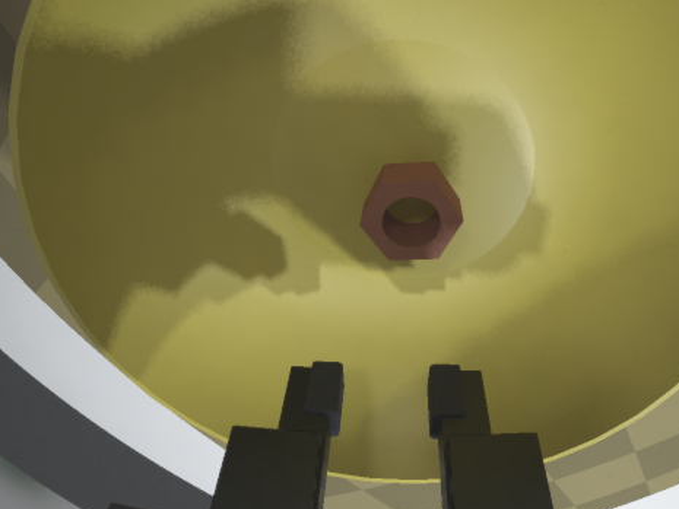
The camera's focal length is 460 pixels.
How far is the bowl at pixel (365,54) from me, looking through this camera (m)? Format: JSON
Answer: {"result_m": 0.116}
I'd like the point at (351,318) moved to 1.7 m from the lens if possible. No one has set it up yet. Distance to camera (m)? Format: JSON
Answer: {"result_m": 0.165}
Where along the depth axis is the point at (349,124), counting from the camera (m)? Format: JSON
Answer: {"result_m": 0.128}
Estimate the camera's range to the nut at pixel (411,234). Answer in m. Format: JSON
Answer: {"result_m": 0.139}
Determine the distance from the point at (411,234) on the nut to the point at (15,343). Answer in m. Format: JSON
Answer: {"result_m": 0.25}
